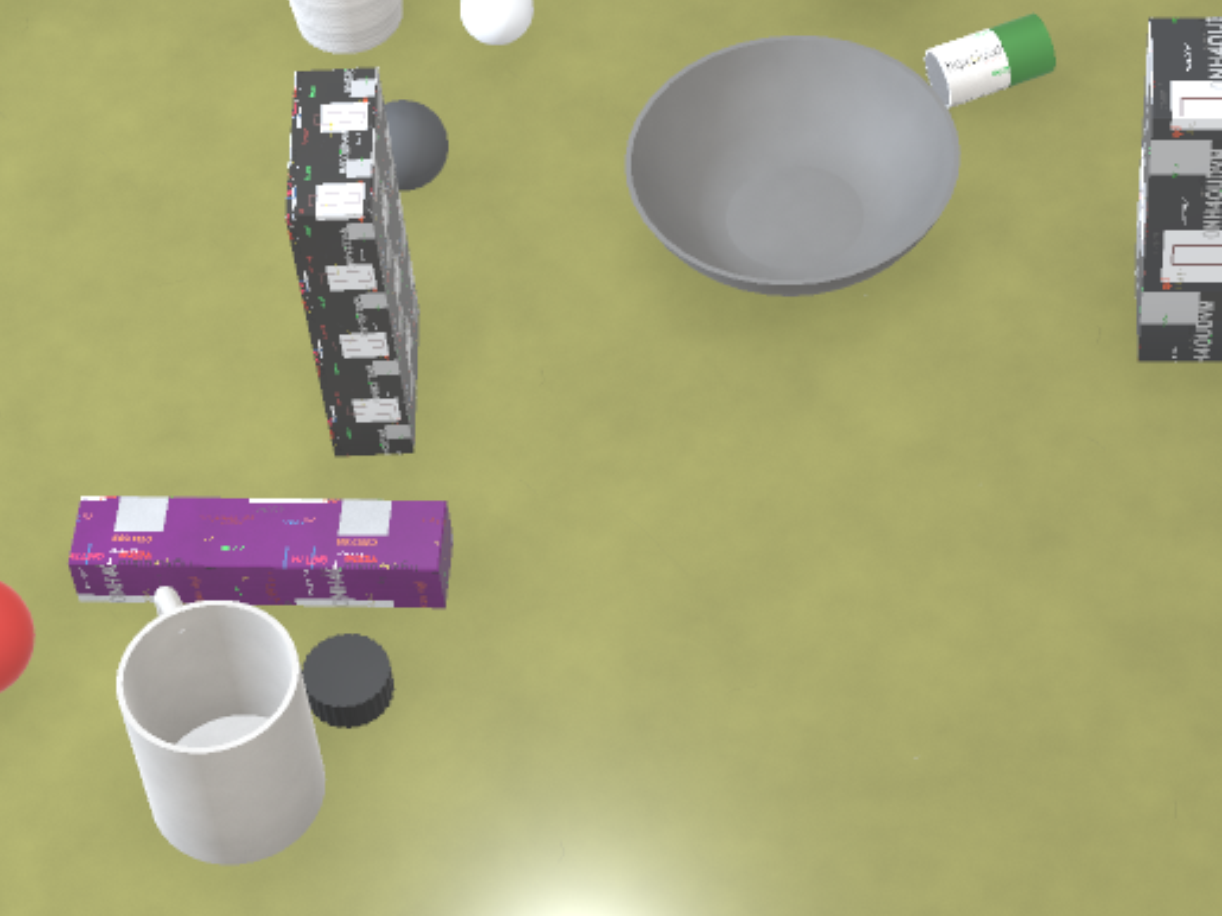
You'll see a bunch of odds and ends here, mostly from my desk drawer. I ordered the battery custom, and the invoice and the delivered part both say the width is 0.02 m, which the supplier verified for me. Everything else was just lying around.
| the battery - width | 0.02 m. |
